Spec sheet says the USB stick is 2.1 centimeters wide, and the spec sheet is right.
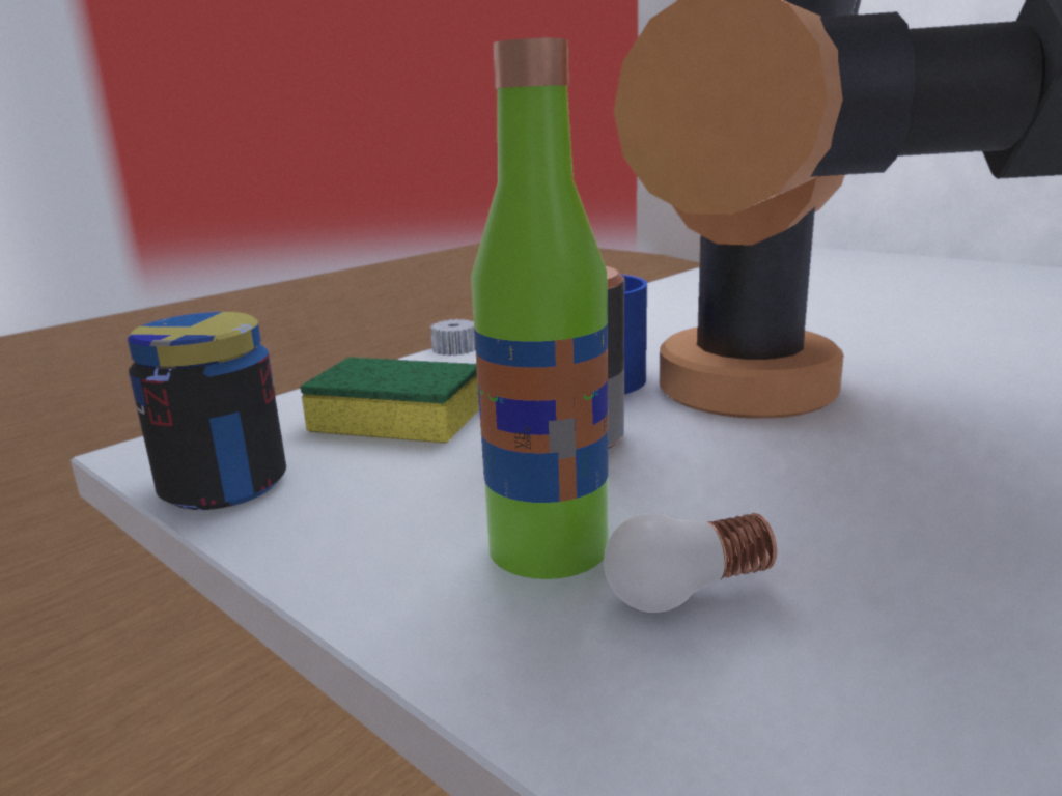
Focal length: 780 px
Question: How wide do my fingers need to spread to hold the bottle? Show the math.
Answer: Depth: about 33.6 cm
Edge pixels: (473, 310), (606, 306)
Span in the image = sqrt((606 - 473)^2 + (310 - 306)^2) = 133 px
Physical span = depth * span in the image / focal length = 33.6 * 133 / 780 = 5.7 cm
